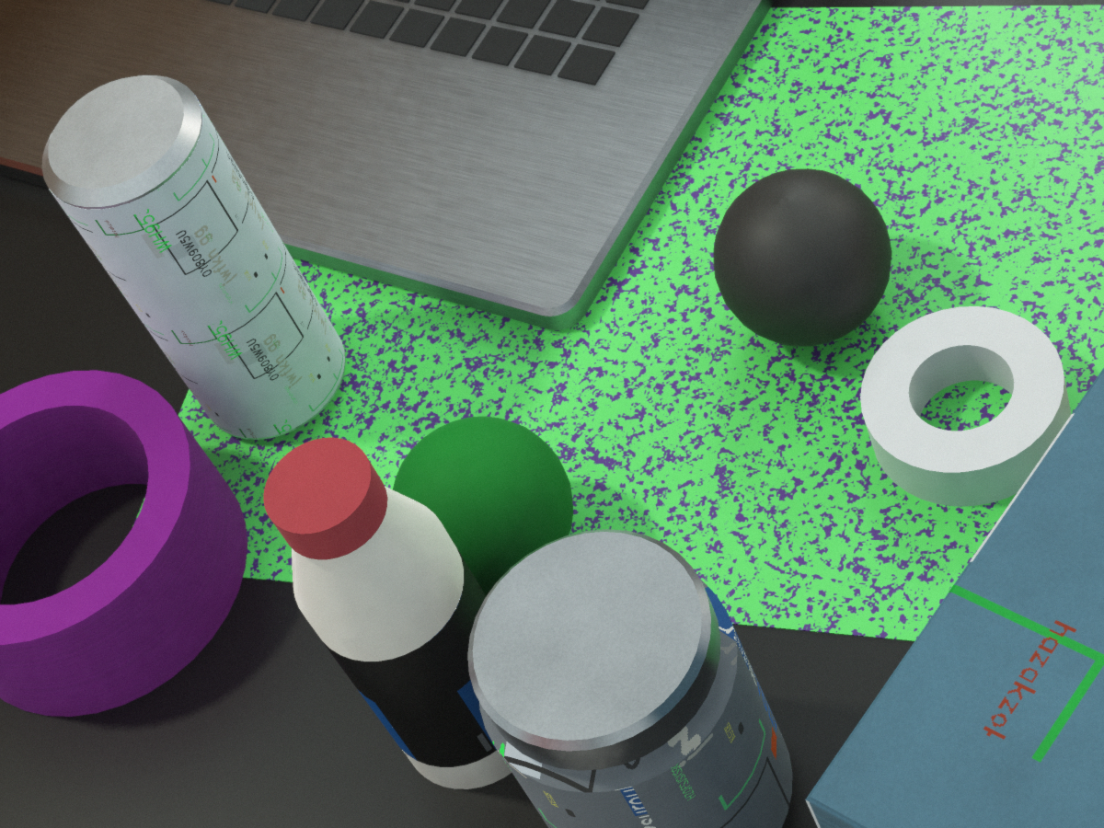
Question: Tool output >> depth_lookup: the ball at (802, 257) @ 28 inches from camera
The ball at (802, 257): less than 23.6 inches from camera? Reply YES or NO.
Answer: NO.

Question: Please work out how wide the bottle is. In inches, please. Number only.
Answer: 1.7

